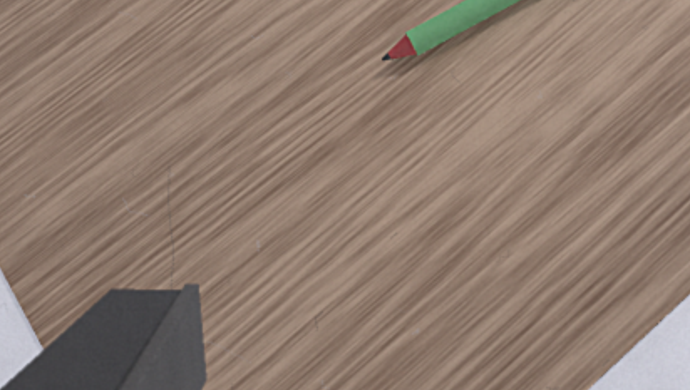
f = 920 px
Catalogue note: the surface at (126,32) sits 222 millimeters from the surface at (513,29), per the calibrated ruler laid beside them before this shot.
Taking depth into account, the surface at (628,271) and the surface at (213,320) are 185 millimeters apart.
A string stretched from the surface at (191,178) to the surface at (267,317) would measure 89 millimeters.
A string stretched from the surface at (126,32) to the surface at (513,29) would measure 222 millimeters.
